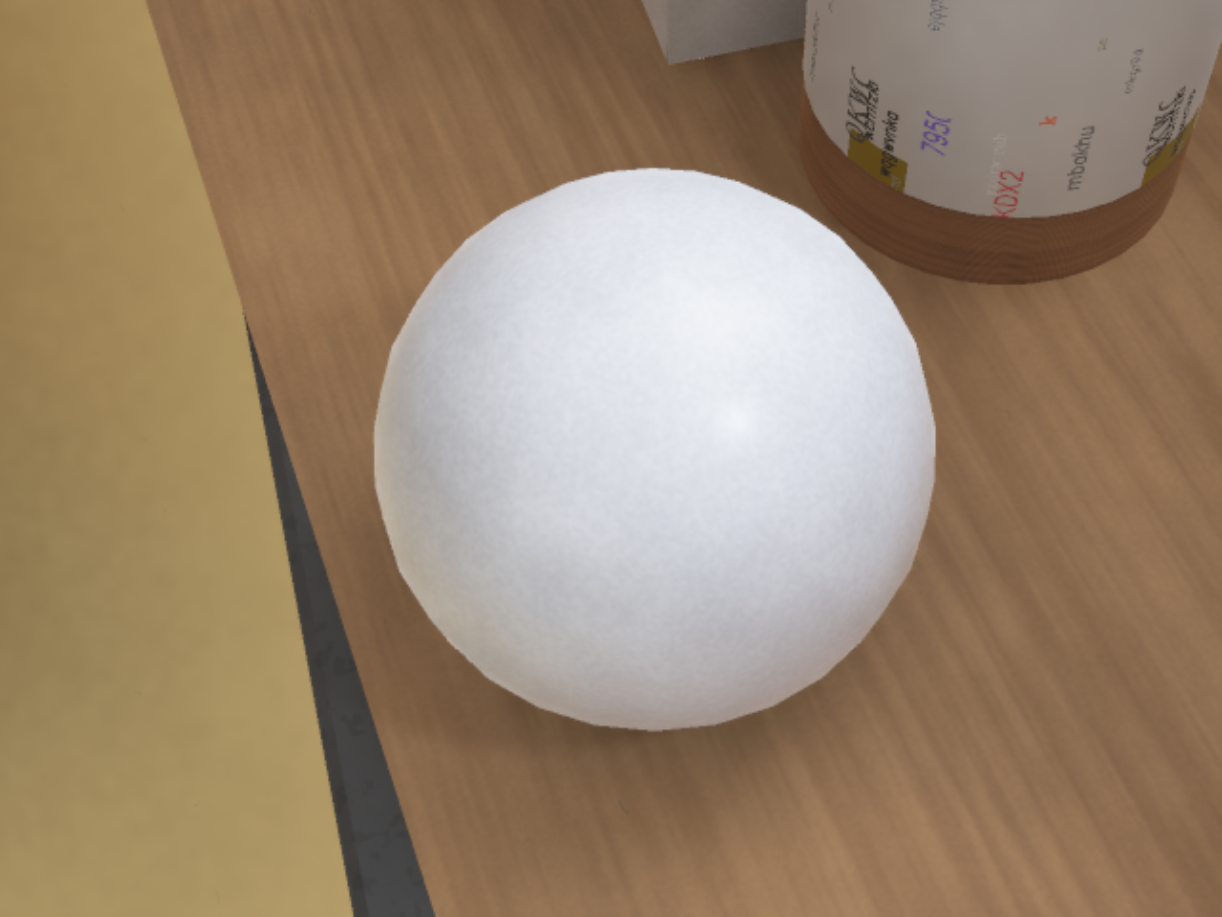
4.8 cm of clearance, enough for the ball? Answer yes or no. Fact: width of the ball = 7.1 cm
No.
